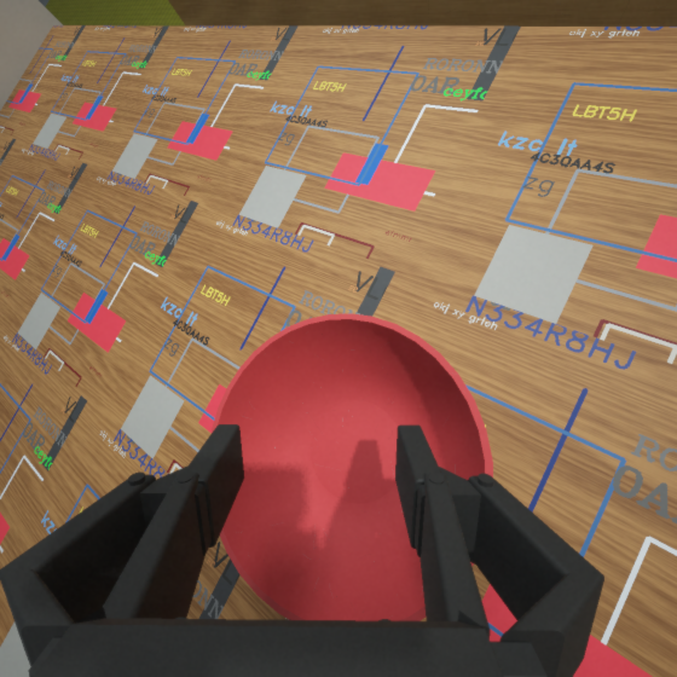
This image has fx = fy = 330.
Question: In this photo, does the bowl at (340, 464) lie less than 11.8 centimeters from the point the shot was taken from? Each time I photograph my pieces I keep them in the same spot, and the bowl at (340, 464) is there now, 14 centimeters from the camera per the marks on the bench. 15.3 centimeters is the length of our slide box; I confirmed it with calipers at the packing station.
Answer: No.

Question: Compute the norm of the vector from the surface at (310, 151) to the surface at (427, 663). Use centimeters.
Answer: 21.6

